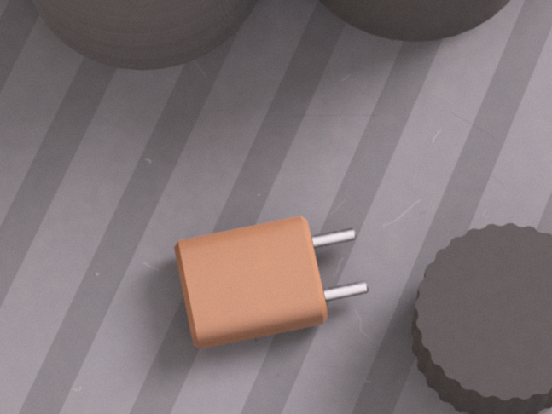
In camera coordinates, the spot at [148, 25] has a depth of 618 mm.
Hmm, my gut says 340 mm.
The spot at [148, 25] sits 618 mm from the camera.
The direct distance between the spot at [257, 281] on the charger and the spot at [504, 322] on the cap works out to 82 mm.
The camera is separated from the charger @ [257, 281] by 607 mm.
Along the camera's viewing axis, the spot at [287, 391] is 611 mm out.
